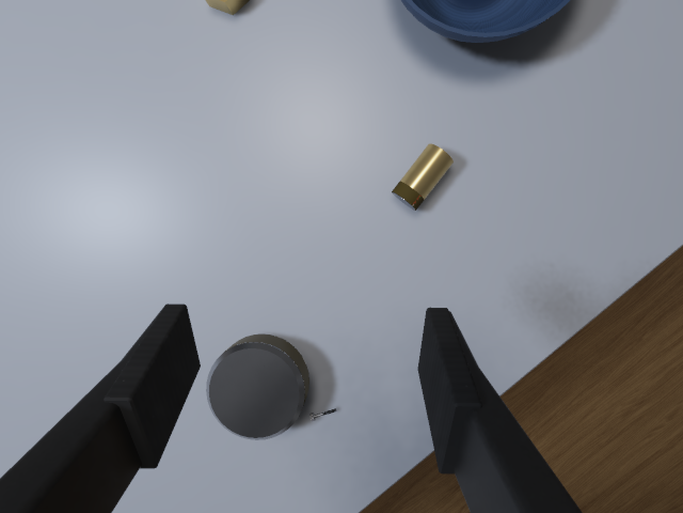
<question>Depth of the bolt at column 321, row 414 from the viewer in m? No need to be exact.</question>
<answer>Approx. 0.36 metres</answer>
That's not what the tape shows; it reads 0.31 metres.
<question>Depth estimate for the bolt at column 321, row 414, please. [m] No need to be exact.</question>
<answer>0.31 metres</answer>
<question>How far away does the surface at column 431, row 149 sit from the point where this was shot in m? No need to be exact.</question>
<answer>Approx. 0.28 metres</answer>
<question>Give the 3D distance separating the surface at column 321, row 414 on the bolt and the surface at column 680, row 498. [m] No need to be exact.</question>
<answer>Approx. 1.33 metres</answer>
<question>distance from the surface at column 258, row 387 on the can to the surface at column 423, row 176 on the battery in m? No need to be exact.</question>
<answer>Approx. 0.19 metres</answer>
